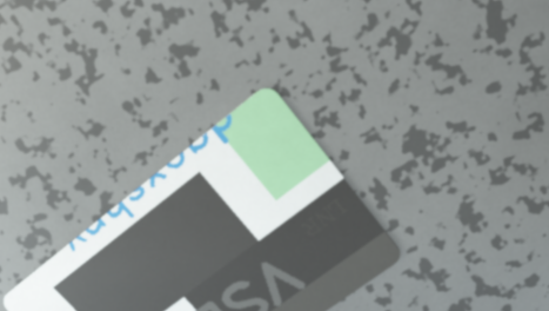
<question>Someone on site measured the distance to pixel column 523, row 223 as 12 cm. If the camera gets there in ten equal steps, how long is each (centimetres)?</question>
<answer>1.2 cm.</answer>
